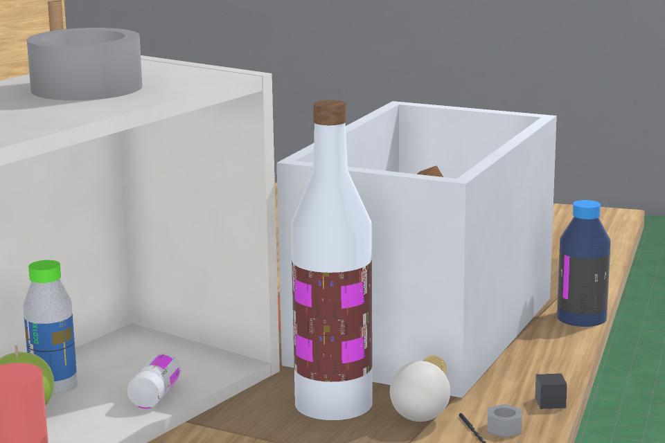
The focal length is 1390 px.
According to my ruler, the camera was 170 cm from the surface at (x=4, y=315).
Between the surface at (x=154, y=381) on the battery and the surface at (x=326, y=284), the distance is 23 cm.
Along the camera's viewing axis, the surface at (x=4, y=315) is 170 cm out.
